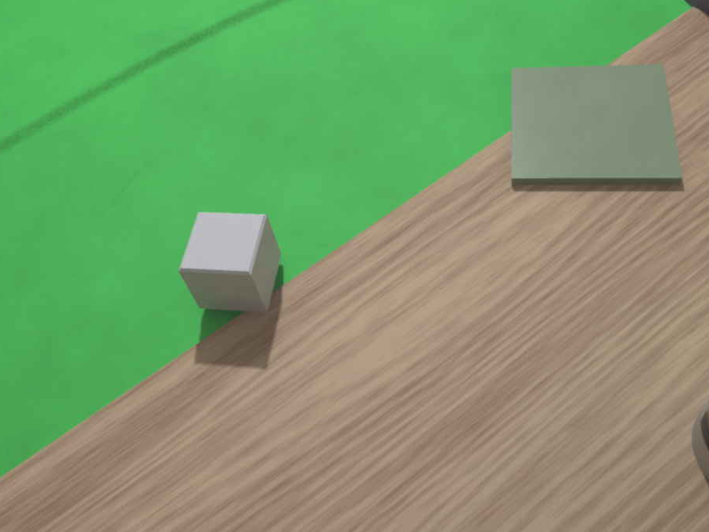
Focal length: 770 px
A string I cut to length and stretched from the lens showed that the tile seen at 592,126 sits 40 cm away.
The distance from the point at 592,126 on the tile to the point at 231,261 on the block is 20.1 cm.
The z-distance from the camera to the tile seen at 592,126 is 40 cm.
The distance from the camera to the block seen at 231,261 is 34.5 cm.
